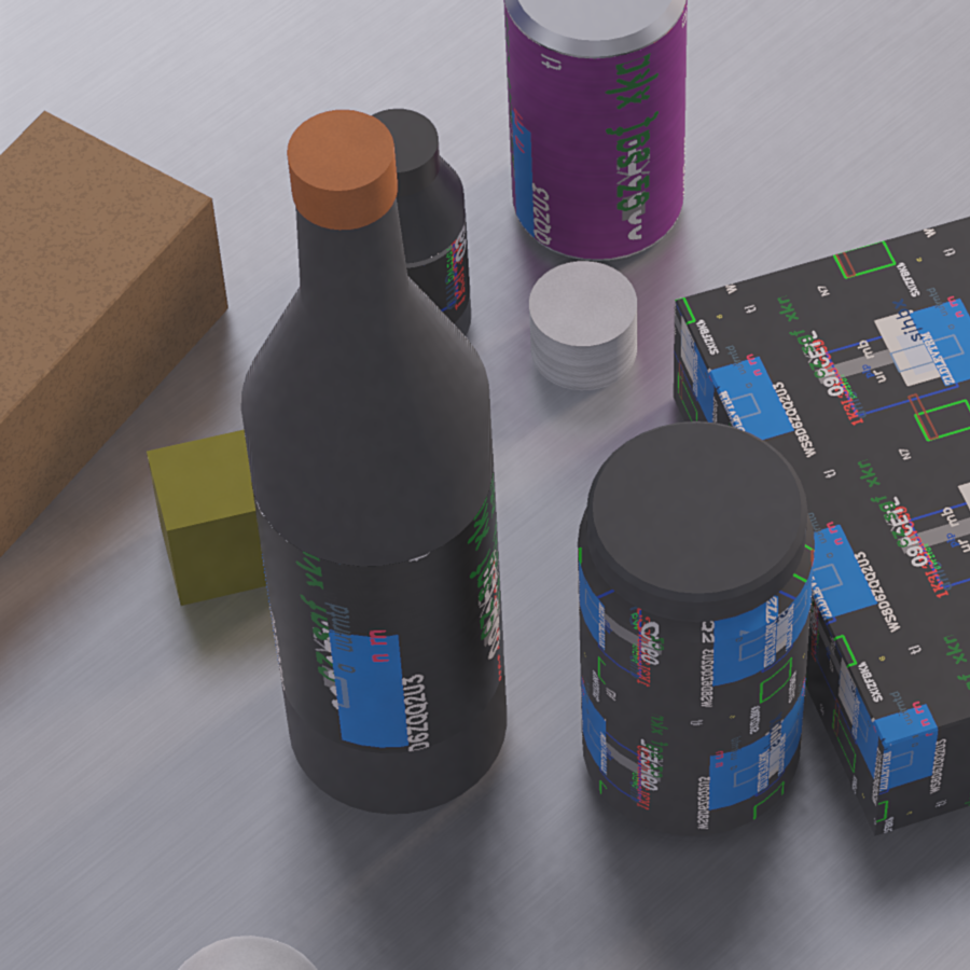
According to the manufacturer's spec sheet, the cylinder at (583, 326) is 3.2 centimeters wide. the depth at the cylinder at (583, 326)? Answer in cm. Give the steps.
Real size ≈ 3.2 cm (from the question)
Edges: (530, 326), (636, 326)
Size in pixels = 636 − 530 = 106 px
Focal length ≈ 3630 px
Distance = focal length × real size ÷ size in pixels = 3630 × 3.2 ÷ 106 = 109.6 cm
